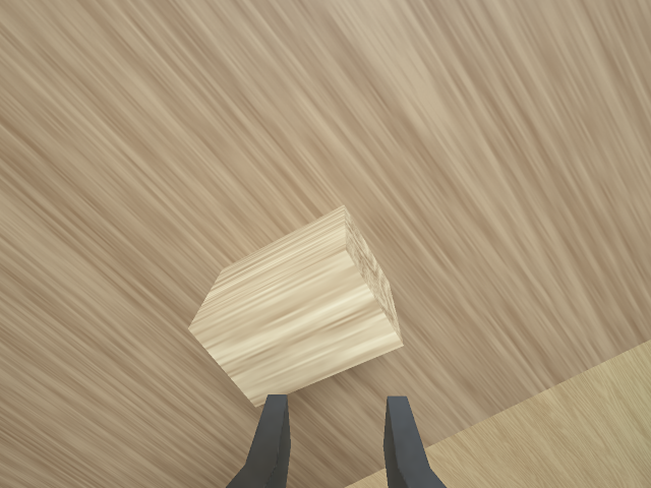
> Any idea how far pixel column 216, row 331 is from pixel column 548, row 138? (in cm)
Approx. 16.8 cm
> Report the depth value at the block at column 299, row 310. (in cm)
Approx. 15.3 cm
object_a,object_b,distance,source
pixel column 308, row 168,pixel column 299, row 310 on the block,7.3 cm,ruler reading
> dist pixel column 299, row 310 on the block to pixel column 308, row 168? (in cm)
7.3 cm
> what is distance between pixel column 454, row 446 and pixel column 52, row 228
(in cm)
Approx. 149.2 cm
